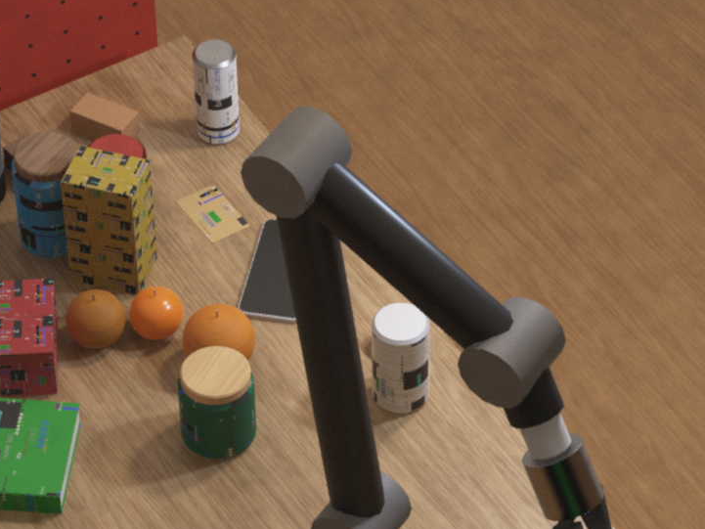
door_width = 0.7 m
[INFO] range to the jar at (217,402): 3.8 m.
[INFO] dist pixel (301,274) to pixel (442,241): 2.1 m.
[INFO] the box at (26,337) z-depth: 3.9 m.
